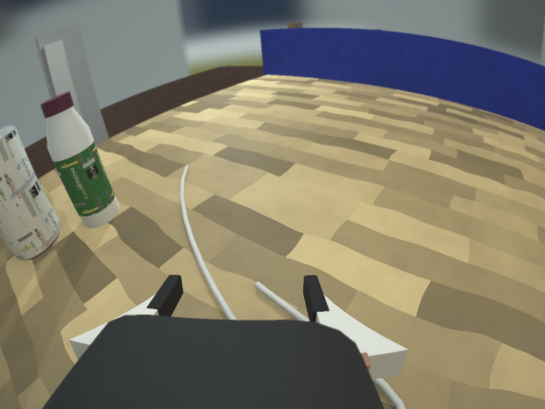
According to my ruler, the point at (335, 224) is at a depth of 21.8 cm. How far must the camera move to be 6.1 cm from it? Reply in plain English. Going by the figure you gave, it's 15.7 cm.
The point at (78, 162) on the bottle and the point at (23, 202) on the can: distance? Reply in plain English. A straight line from the point at (78, 162) on the bottle to the point at (23, 202) on the can would be 6.8 cm long.
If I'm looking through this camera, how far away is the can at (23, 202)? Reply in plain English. Measured from the camera, the can at (23, 202) is 18.1 cm away.
